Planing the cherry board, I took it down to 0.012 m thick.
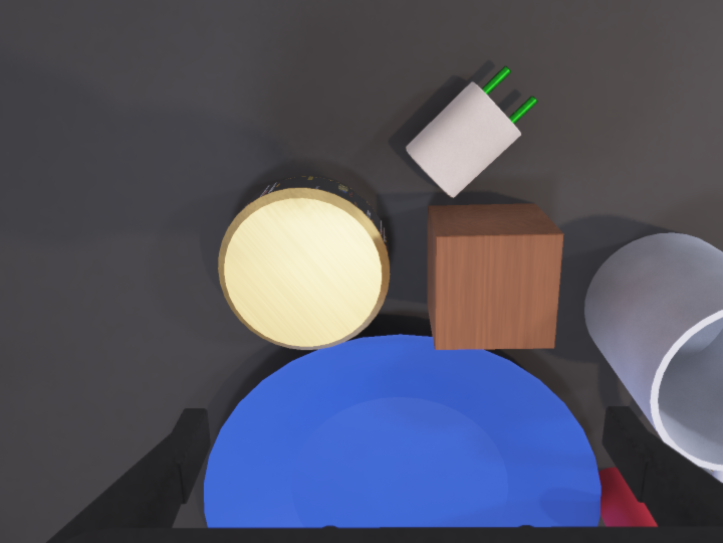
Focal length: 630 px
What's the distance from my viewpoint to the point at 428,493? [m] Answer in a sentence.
The point at 428,493 sits 0.389 m from the camera.
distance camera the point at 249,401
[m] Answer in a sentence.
Measured from the camera, the point at 249,401 is 0.348 m away.
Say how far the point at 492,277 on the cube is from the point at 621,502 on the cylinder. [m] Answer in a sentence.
In the real scene, the point at 492,277 on the cube and the point at 621,502 on the cylinder are separated by 0.169 m, point to point.
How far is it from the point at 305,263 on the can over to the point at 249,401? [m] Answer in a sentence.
Going straight from the point at 305,263 on the can to the point at 249,401 covers 0.092 m.
